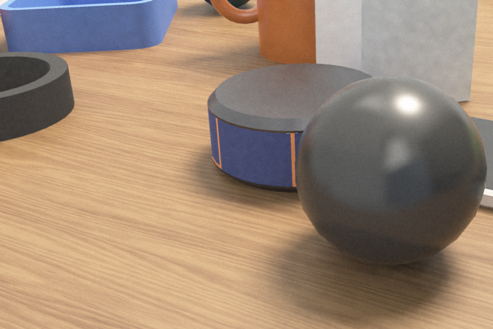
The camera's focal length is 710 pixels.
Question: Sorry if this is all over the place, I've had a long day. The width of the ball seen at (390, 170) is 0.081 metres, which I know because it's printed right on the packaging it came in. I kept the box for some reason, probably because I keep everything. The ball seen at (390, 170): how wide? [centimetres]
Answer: 8.1

